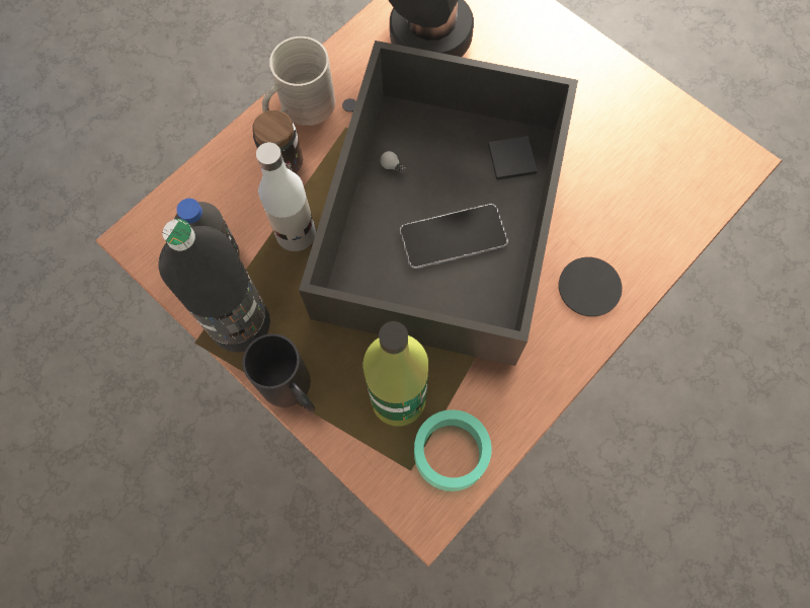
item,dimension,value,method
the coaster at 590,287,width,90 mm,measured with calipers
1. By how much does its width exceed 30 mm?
60 mm
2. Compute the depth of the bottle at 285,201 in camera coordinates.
About 1000 mm
